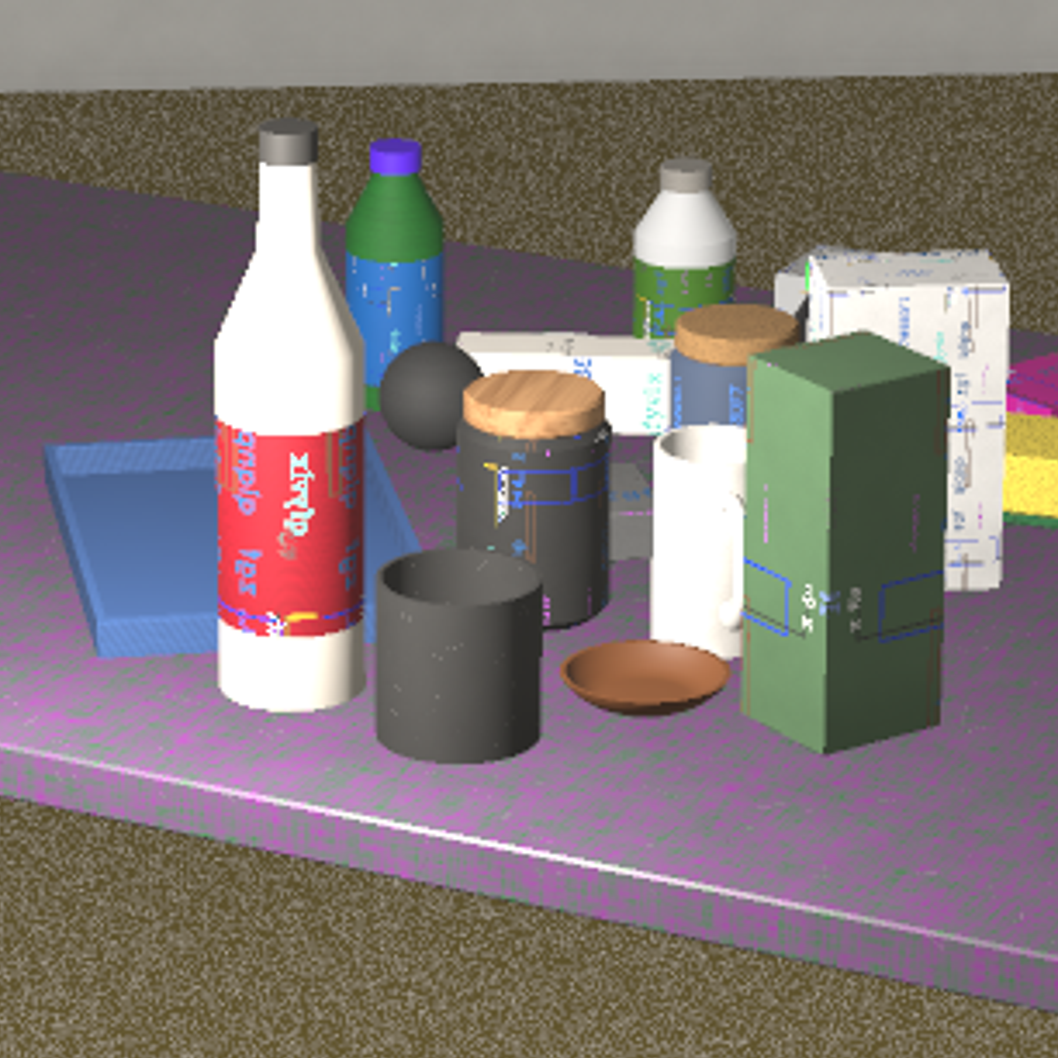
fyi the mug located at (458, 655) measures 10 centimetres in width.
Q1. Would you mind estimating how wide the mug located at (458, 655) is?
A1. 10 centimetres

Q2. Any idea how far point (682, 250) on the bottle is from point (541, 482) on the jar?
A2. 49 centimetres

